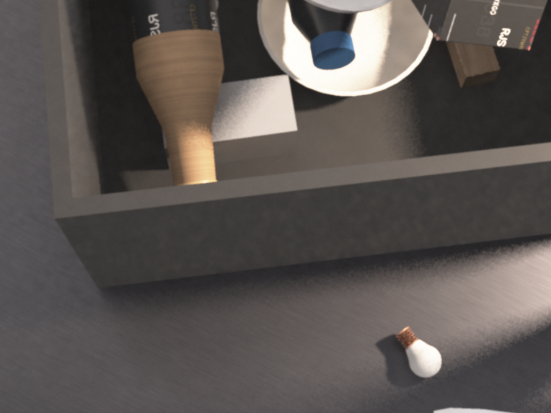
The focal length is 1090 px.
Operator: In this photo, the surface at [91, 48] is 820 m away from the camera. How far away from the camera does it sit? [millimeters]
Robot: 820 m can't be right. It looks like about 822 millimetres.
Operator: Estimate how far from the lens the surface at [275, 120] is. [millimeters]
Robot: about 763 millimetres
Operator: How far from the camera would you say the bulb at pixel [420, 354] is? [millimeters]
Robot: about 742 millimetres
